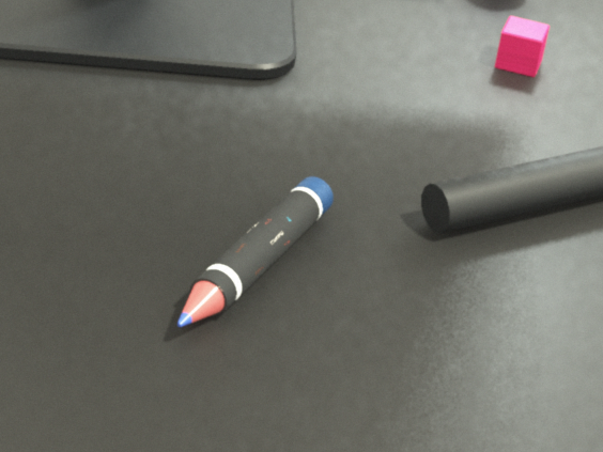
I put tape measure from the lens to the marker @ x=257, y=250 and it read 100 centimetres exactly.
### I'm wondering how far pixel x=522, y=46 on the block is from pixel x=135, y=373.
49.9 centimetres

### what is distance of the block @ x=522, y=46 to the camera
127.6 centimetres

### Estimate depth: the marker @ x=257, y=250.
100 centimetres

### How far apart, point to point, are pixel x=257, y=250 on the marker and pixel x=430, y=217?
14.3 centimetres

